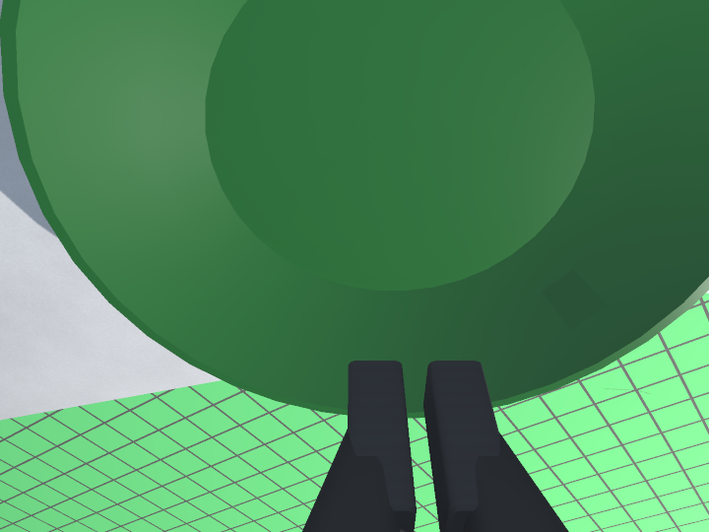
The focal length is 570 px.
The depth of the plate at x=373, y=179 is 15.1cm.
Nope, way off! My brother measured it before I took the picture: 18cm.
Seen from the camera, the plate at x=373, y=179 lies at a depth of 18cm.
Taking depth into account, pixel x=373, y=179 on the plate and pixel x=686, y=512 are 27.2cm apart.
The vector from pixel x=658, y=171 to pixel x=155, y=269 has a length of 15.8cm.
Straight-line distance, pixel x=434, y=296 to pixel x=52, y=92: 13.6cm.
